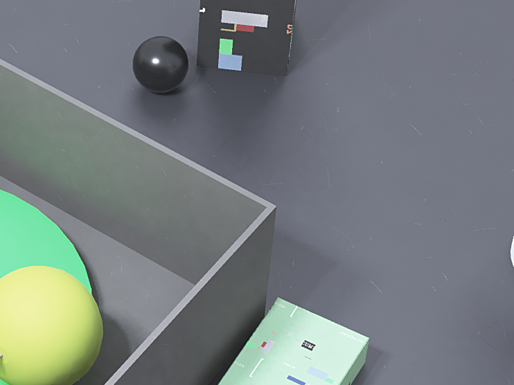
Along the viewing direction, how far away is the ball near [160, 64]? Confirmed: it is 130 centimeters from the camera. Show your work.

Distance from the camera ≈ 130.0 cm (your figure)
So the depth is 130.0 cm.
